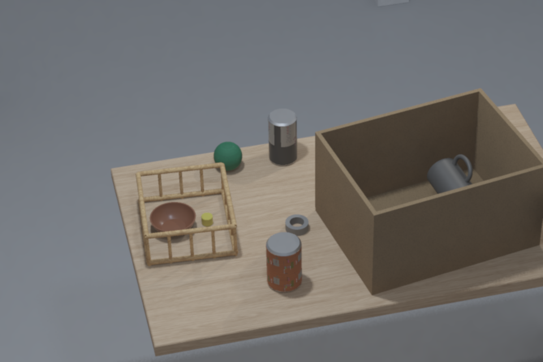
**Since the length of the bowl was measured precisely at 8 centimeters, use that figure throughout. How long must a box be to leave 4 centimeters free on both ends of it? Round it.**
That comes to 16 centimeters.

